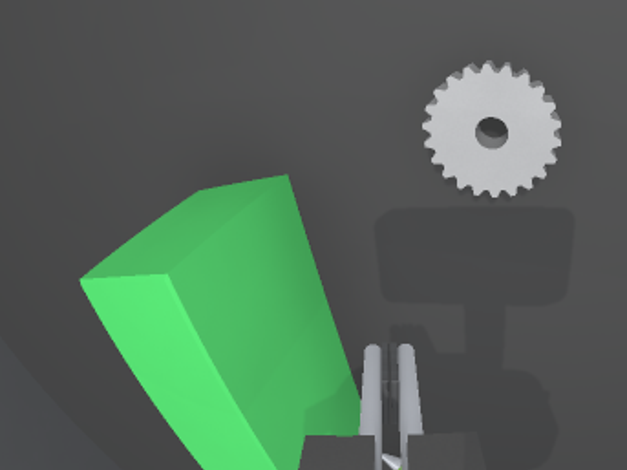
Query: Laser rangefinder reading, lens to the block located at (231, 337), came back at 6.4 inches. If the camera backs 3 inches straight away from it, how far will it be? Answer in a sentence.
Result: Going by the figure you gave, it's 9.4 inches.
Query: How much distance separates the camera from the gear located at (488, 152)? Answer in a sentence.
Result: The distance from the camera to the gear located at (488, 152) is 5.8 inches.
